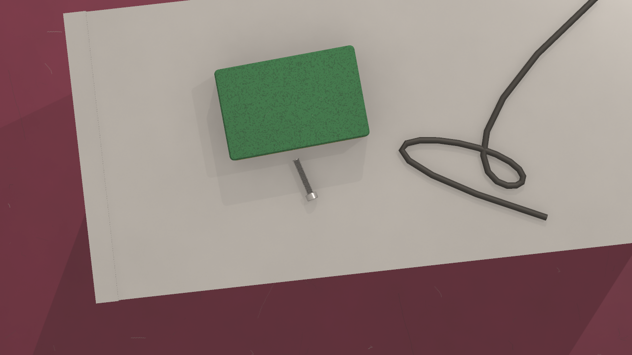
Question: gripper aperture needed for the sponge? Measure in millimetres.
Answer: Around 60mm, I'd say.

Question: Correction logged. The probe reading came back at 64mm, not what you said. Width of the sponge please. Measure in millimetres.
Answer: Using the given value, 64mm.

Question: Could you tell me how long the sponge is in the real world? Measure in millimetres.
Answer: 98mm end to end.

